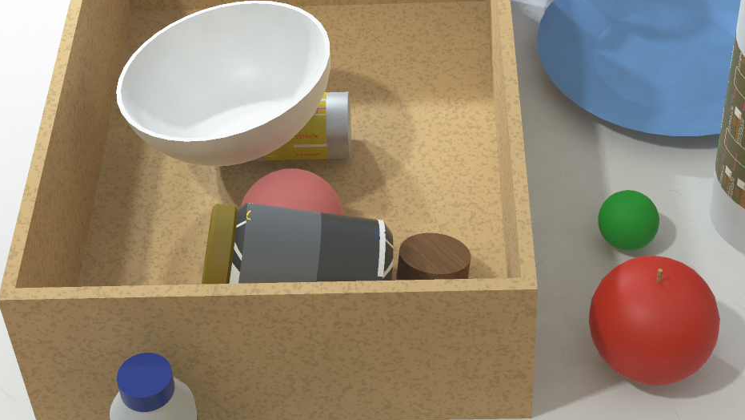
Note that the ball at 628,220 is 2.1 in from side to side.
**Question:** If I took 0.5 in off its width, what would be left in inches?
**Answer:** 1.6 in

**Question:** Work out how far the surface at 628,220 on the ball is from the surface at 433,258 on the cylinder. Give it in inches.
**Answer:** Approximately 7 in

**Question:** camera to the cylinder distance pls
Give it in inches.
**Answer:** Approximately 51.7 in

